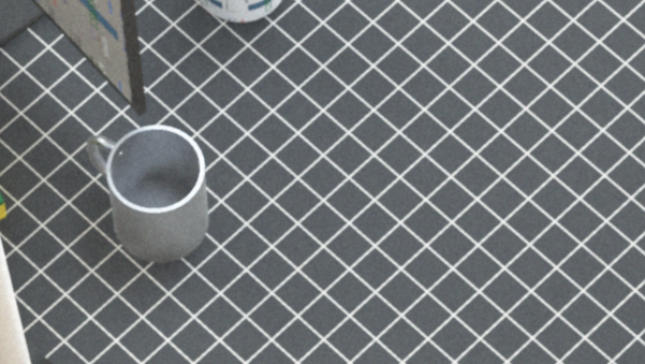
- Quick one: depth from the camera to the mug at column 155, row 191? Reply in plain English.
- The mug at column 155, row 191 sits about 3.51 m away.
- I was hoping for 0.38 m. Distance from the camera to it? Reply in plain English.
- The mug at column 155, row 191 sits about 3.51 m away.
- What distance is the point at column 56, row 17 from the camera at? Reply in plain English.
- The depth is 3.46 m.
